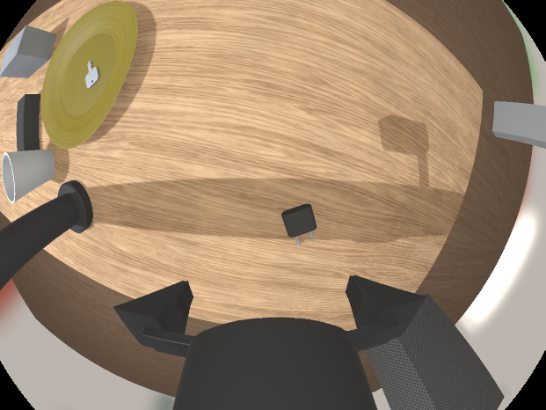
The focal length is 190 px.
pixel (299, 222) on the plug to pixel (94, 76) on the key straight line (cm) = 35.8
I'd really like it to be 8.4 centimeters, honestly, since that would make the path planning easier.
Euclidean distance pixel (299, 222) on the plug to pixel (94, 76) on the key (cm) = 35.8
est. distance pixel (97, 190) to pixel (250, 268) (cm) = 26.8
